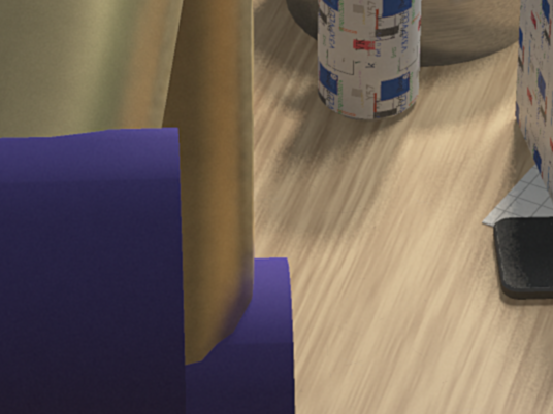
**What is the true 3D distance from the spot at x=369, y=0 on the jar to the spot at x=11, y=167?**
0.88 metres

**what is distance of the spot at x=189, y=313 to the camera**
1.64 metres

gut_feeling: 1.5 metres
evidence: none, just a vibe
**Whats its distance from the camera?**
1.64 metres

